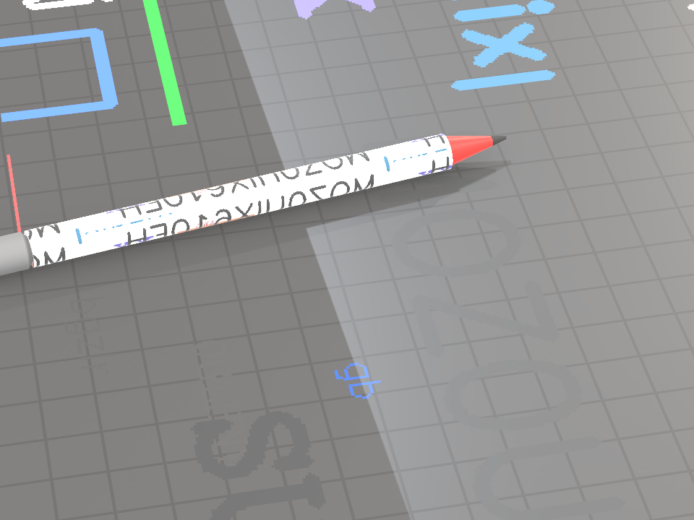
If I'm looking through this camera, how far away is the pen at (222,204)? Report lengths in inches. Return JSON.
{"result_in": 17.8}
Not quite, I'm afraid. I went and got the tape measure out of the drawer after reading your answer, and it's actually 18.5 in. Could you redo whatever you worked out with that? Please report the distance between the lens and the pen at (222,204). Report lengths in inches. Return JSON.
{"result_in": 18.5}
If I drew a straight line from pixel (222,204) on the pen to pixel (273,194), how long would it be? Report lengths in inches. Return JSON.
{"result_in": 0.4}
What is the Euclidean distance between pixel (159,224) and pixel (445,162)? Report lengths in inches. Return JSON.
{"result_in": 2.4}
